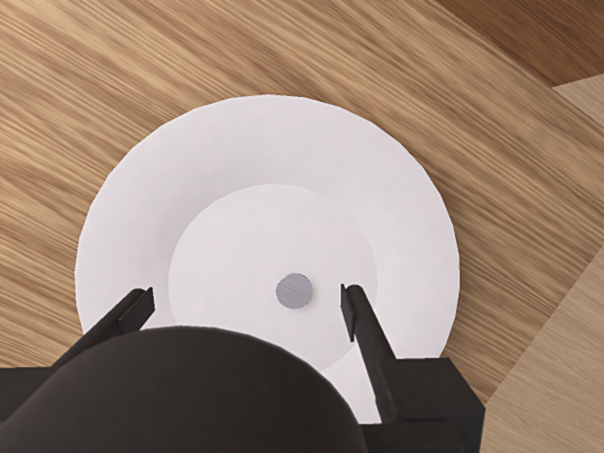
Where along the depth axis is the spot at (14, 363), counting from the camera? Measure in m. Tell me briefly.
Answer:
Looks like 0.232m.
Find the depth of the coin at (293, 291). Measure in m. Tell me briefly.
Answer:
Roughly 0.231m.
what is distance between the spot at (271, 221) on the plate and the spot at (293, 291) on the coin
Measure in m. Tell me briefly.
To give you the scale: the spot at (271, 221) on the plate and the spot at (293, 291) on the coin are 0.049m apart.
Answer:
It comes to 0.049m.
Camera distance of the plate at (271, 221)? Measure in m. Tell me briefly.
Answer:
The depth is 0.224m.
